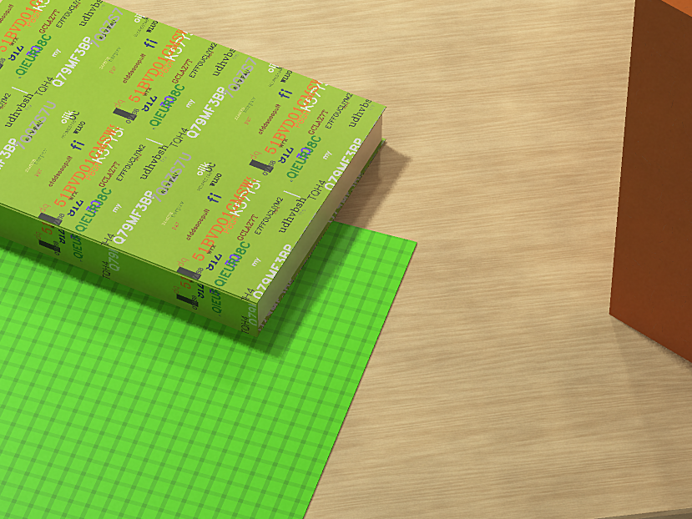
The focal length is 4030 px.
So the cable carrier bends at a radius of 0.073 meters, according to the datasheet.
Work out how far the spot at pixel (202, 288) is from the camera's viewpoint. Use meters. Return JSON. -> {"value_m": 2.33}
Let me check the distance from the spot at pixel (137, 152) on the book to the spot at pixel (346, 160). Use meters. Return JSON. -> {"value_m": 0.12}
